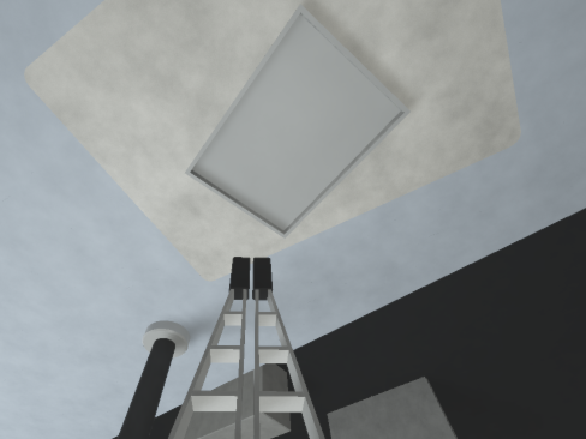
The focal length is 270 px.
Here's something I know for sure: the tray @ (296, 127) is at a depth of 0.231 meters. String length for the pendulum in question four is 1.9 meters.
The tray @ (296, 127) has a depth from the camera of 0.231 meters.
